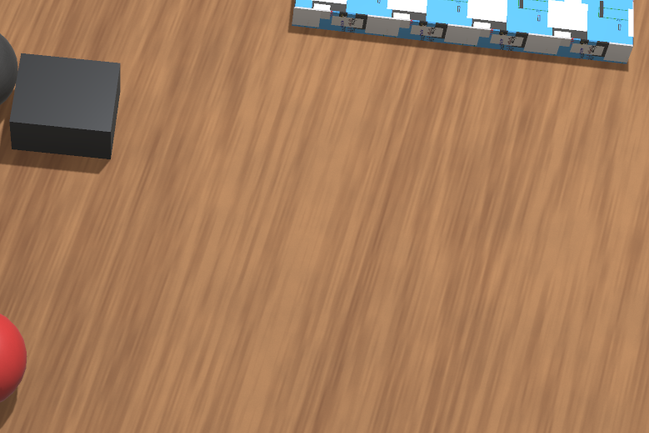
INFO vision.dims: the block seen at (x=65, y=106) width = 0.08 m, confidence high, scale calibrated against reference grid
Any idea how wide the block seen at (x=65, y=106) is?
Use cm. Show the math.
Real size ≈ 8.0 cm (as stated)
No estimate is needed, so the answer is 8.0 cm.
